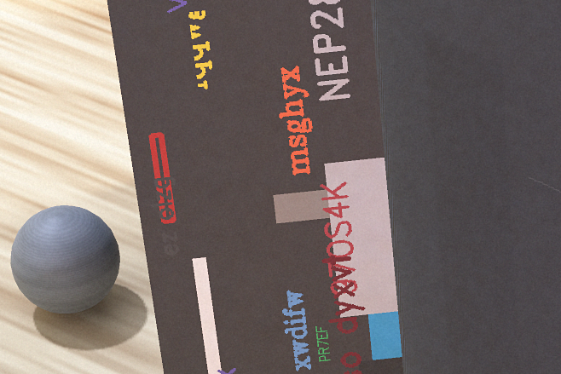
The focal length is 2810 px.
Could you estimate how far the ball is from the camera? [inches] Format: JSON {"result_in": 27.7}
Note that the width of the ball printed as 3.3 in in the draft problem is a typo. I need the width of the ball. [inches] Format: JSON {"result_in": 1.1}
